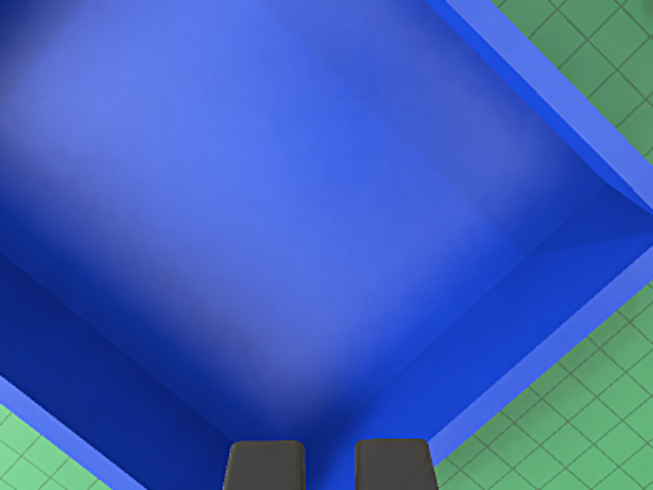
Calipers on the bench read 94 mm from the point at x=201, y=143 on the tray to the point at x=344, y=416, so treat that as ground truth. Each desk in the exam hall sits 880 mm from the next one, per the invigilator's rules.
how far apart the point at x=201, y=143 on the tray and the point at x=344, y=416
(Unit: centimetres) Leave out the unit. 9.4
